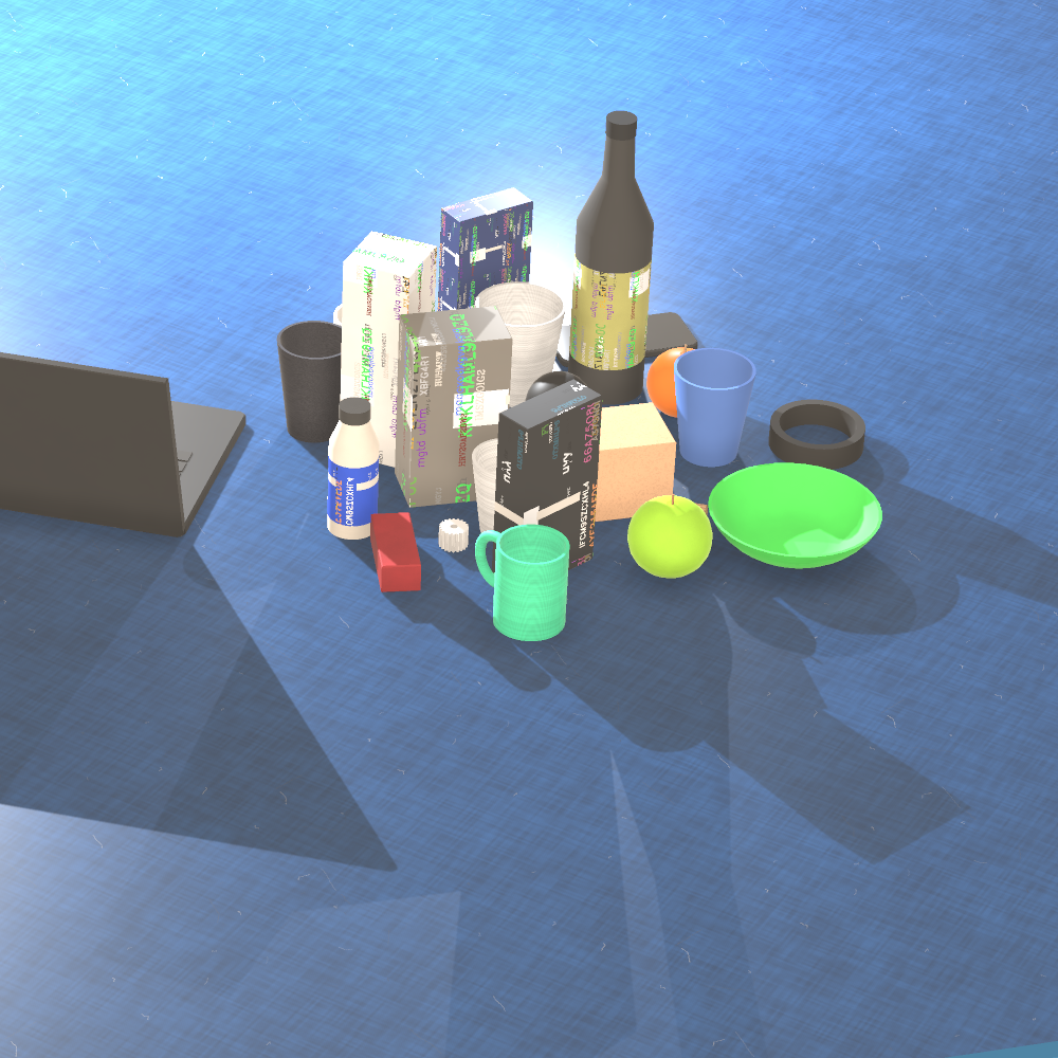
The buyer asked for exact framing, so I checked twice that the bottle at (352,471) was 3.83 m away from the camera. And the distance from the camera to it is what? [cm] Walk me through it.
Depth ≈ 383.0 cm (given)
No estimate is needed, so the answer is 383.0 cm.
